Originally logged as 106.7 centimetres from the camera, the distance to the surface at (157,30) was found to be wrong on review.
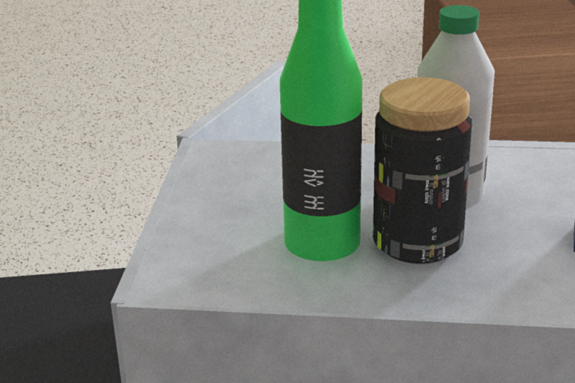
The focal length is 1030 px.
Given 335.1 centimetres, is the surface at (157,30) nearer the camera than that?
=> nope
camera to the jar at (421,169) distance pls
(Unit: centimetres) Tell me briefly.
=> Around 73.4 centimetres.
